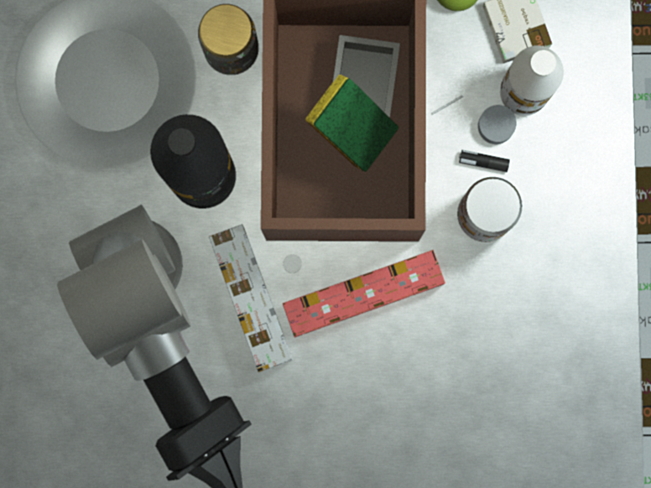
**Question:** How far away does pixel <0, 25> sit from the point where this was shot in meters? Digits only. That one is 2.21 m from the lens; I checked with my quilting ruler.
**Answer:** 2.21

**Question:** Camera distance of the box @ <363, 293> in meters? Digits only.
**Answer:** 2.14

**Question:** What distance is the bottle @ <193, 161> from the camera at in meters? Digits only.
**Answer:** 1.92

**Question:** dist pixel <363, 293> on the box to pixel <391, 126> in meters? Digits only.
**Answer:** 0.22

